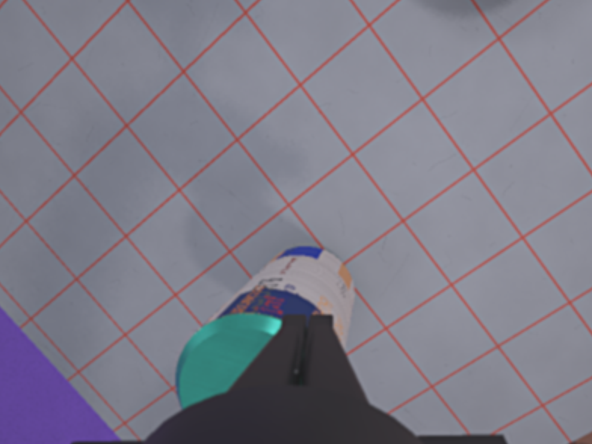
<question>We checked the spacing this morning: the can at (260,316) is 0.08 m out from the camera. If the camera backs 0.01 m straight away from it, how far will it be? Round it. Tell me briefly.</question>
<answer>Going by the figure you gave, it's 0.09 m.</answer>
